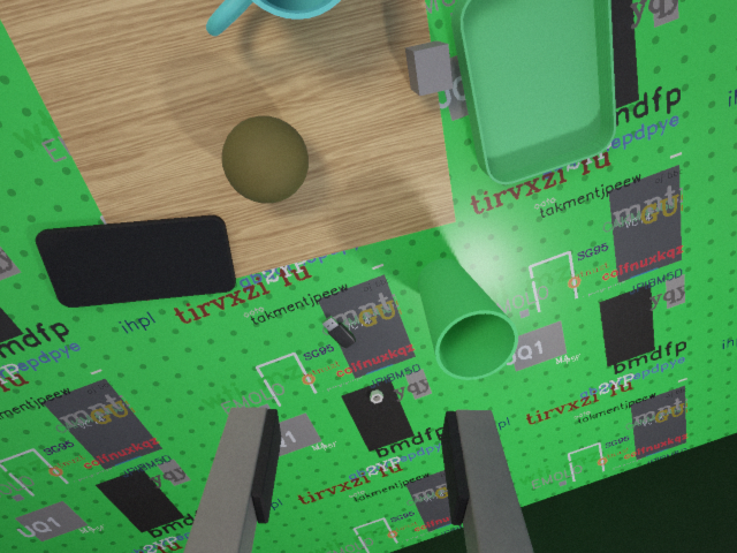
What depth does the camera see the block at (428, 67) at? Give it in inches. It's about 15 inches away.
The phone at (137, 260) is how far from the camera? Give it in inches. The phone at (137, 260) sits about 17.7 inches away.
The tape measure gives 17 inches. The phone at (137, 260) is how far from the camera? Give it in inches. The answer is 17 inches.
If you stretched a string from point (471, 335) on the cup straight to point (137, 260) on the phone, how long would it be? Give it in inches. I get 11.6 inches.
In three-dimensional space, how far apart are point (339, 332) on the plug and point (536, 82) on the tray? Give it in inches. Straight line: 11.1 inches.
